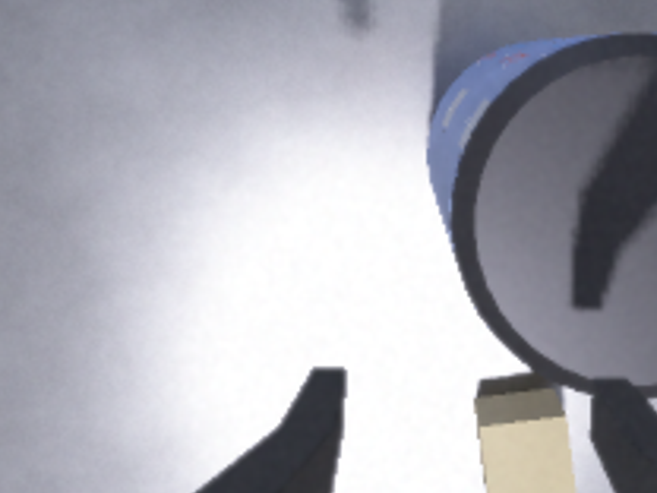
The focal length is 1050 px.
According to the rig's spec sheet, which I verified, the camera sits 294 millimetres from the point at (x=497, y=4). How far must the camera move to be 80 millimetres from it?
214 millimetres
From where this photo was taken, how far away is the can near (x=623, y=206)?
181 millimetres
